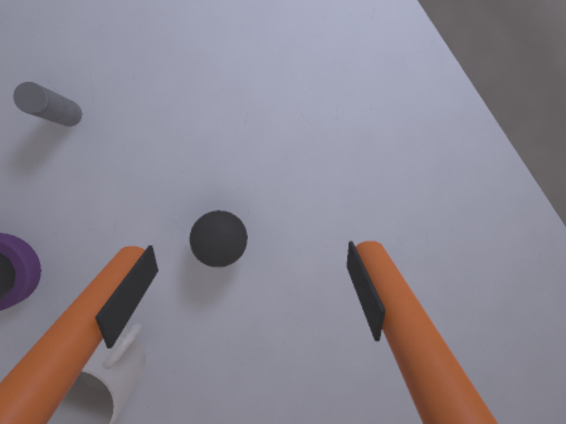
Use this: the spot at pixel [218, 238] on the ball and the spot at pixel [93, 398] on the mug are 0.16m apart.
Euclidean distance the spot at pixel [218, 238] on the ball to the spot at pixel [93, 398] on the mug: 0.16m
